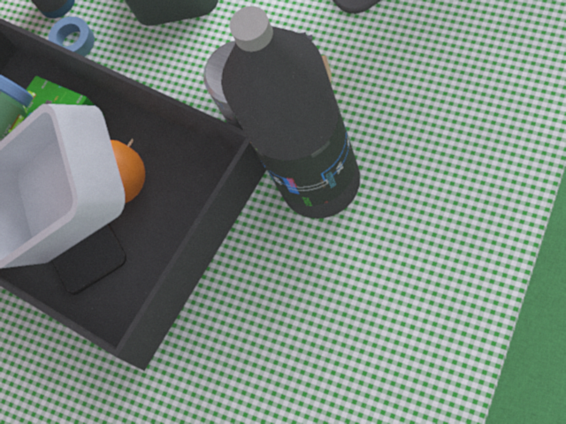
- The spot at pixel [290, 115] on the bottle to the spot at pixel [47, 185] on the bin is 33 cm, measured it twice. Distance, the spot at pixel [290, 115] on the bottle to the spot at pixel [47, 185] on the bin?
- 33 cm
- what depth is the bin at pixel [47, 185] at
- 91.3 cm
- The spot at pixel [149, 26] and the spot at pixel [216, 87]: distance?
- 23.1 cm
